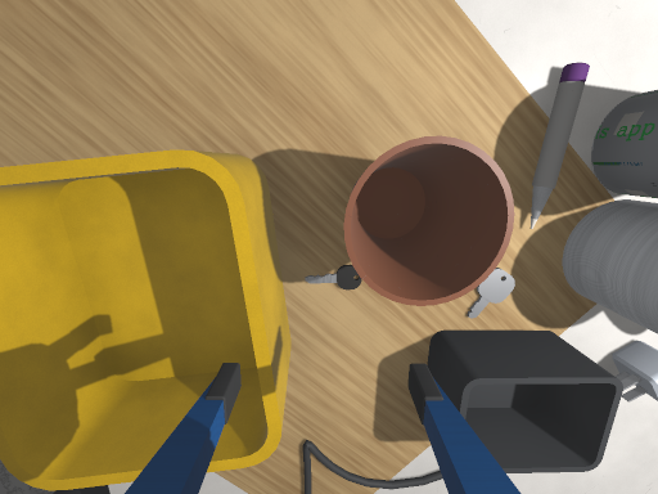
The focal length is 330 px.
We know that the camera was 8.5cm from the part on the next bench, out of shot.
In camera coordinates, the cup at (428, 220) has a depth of 22cm.
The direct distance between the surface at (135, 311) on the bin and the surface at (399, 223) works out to 20cm.
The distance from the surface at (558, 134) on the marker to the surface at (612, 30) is 7cm.
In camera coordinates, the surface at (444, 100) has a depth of 21cm.
